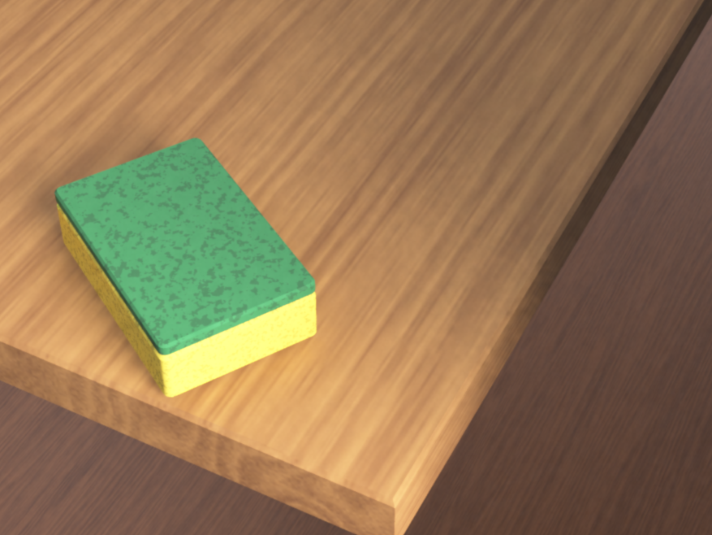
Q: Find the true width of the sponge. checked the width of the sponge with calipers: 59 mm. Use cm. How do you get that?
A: Real span = 5.9 cm, as given
No estimate is needed, so the answer is 5.9 cm.
